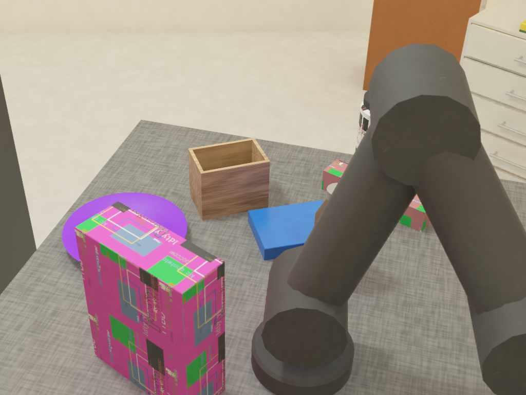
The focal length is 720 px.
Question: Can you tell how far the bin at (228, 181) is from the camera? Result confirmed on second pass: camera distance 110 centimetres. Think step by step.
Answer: Distance ≈ 110.0 cm (your figure)
So the depth is 110.0 cm.
